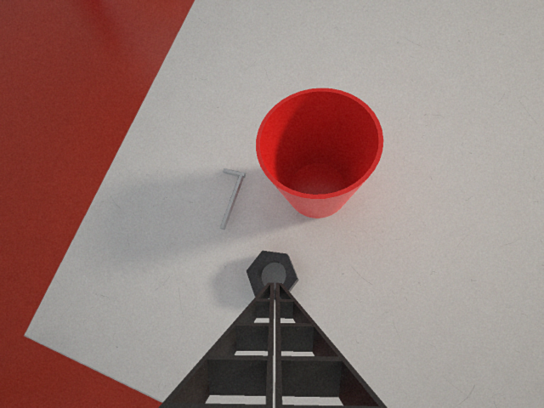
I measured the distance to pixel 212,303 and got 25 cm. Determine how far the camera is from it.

According to the information above, 25 cm.

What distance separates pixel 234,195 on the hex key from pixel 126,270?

Straight line: 13 cm.

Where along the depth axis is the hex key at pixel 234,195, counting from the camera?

The camera is 27.5 cm from the hex key at pixel 234,195.

